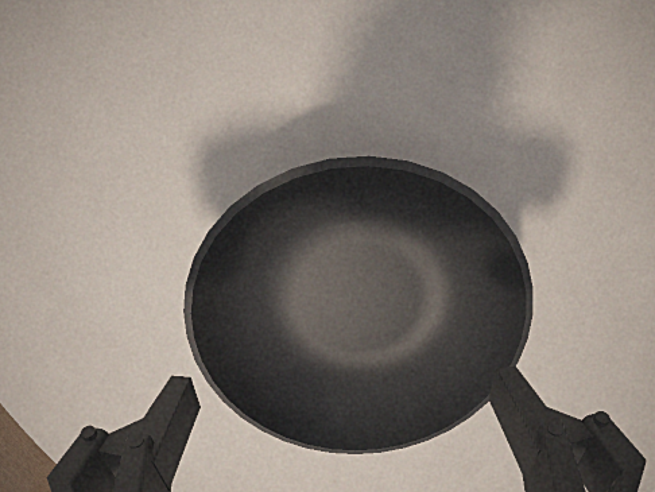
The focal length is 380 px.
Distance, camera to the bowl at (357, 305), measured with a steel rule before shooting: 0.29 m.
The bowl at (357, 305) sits 0.29 m from the camera.
